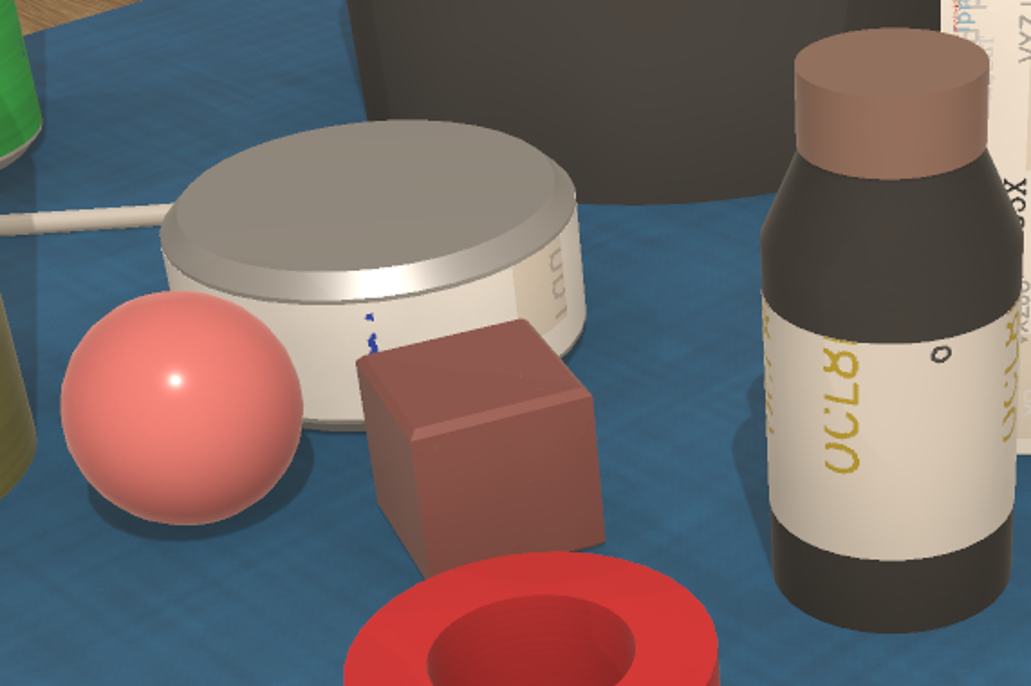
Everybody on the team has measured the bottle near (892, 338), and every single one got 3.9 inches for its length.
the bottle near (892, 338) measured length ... 3.9 inches
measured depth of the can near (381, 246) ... 16.2 inches
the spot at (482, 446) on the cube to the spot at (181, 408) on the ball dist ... 2.1 inches
